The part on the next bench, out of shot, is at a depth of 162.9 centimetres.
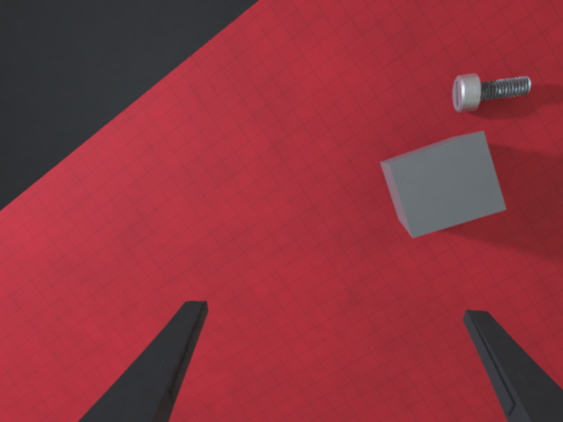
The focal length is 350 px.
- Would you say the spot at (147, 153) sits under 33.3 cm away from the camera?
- Yes.
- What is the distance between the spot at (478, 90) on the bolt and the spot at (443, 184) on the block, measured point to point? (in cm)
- 7.1 cm.
